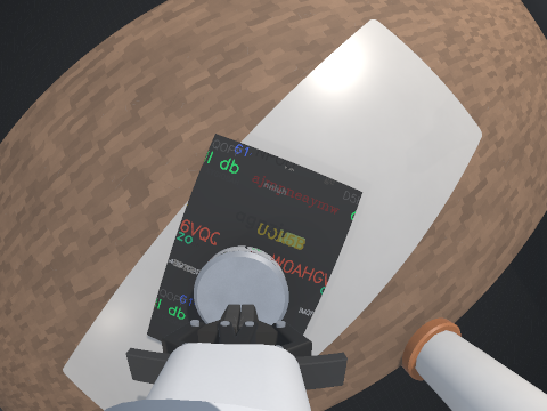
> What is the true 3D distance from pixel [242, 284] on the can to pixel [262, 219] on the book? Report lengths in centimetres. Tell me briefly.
Just about 6.6cm.
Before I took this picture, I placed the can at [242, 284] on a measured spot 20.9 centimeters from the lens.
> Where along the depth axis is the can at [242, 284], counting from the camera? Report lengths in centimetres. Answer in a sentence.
The camera is 20.9cm from the can at [242, 284].
